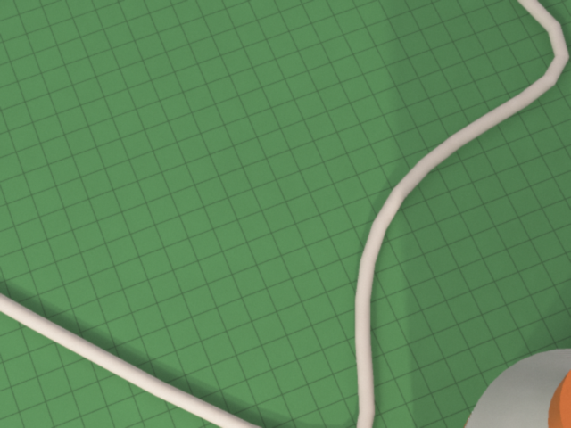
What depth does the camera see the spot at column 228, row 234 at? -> 44.4 cm
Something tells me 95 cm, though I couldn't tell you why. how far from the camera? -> 44.4 cm
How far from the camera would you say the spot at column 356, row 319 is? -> 42.7 cm
